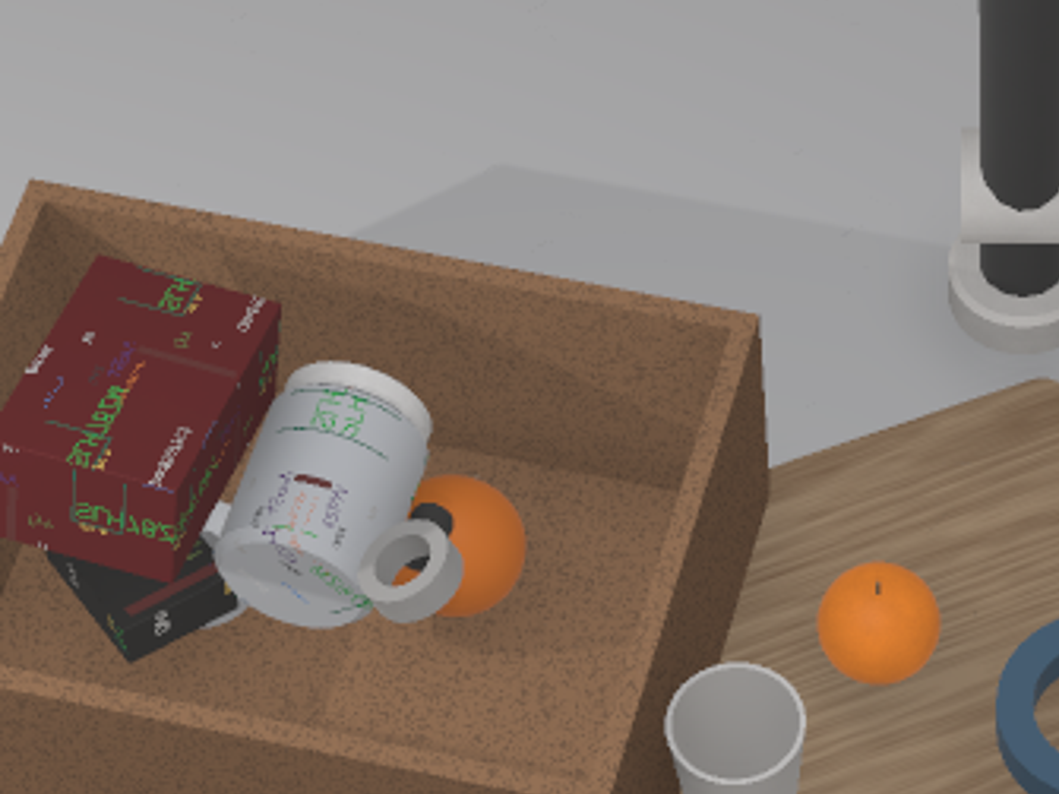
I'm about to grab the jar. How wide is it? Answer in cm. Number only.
8
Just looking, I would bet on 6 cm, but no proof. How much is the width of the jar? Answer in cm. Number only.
8
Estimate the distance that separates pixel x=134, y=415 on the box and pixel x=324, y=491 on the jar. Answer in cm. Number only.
11
